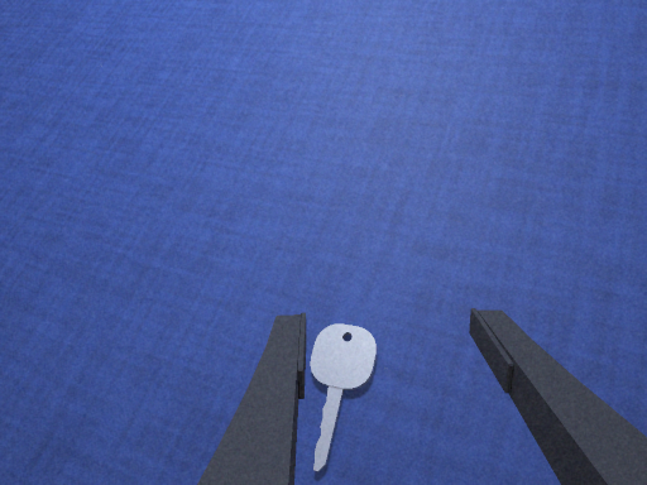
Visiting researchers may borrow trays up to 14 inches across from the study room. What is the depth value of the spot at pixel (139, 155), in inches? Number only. 11.6
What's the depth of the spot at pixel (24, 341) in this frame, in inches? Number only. 9.6
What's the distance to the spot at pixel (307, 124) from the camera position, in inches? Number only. 10.8
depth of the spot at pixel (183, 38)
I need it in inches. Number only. 13.5
